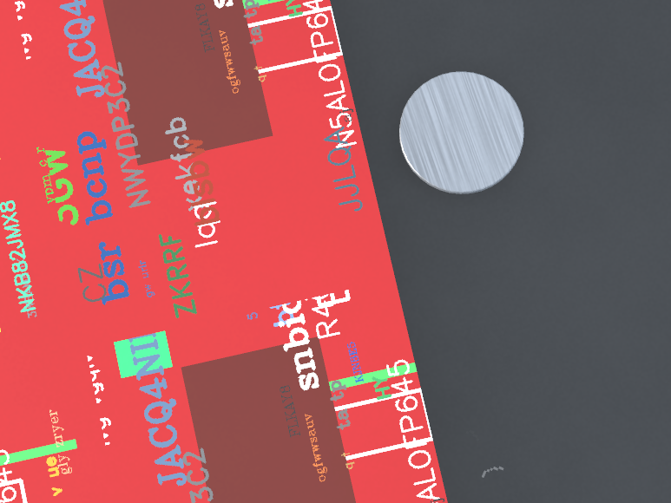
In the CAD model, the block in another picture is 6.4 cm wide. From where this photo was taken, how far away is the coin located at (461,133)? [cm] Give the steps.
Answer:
Physical size: about 2.6 cm
Endpoints: (399, 132), (523, 132)
Size in the image = 523 - 399 = 124 px
Focal length: about 2490 px
Distance = focal length * physical size / size in the image = 2490 * 2.6 / 124 = 52.2 cm
